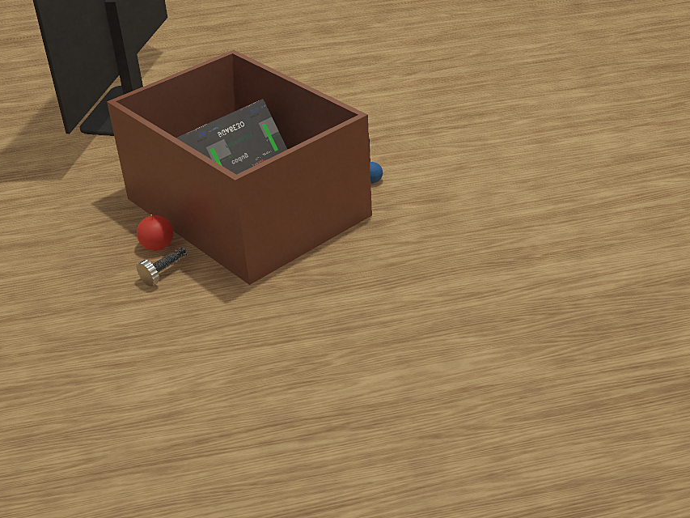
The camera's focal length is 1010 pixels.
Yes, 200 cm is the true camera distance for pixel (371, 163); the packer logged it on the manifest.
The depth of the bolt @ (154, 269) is 176 cm.
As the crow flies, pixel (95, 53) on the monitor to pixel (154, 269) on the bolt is 59 cm.
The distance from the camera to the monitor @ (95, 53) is 210 cm.
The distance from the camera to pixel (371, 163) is 200 cm.
